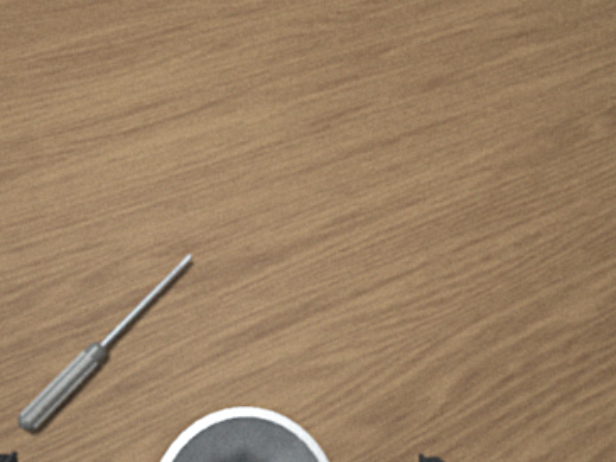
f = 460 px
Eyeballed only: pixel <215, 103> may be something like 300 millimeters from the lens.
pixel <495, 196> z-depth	397 millimeters
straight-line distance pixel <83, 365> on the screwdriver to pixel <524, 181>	370 millimeters
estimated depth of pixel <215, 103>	413 millimeters
